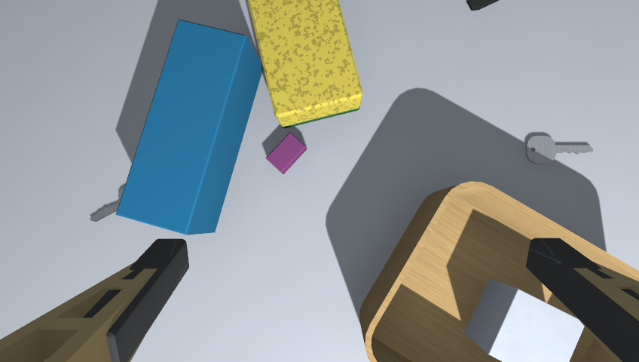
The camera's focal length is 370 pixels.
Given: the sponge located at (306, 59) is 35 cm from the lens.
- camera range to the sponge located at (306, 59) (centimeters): 35
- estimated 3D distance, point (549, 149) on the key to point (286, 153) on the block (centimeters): 26.1
